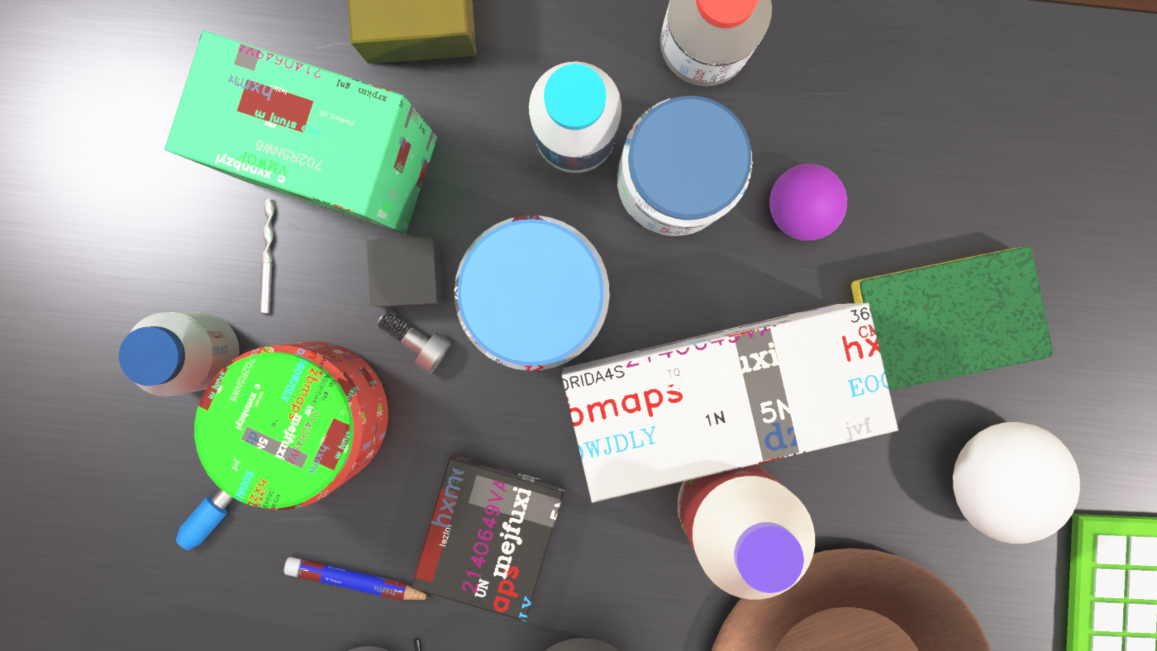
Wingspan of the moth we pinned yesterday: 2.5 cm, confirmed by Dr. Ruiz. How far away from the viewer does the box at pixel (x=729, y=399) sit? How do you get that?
Physical span ≈ 6.9 cm
Edges: (713, 332), (745, 465)
Apparent span = √((745 - 713)² + (465 - 332)²) = 137 px
Focal length ≈ 1380 px
Distance = focal length · physical span / apparent span = 1380 · 6.9 / 137 = 69.5 cm
